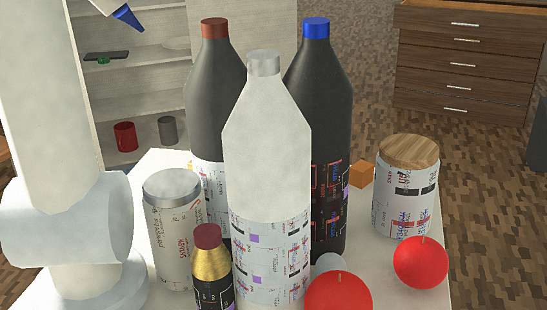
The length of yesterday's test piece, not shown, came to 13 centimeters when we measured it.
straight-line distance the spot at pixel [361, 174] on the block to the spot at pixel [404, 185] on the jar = 15 centimeters
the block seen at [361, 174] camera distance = 79 centimeters
